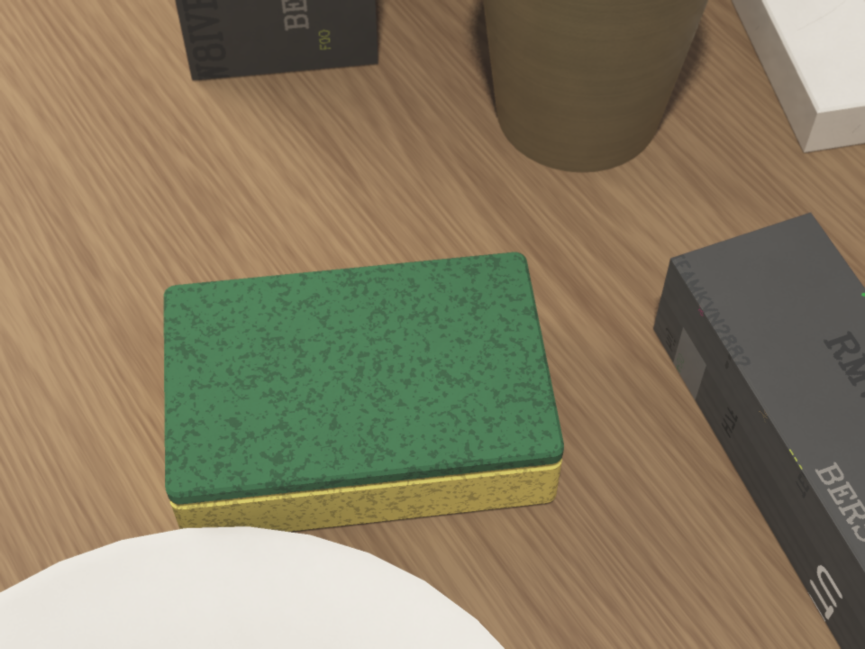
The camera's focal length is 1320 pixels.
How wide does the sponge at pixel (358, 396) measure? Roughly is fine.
7 centimeters
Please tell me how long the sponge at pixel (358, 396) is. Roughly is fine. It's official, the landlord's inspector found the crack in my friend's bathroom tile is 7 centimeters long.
11 centimeters
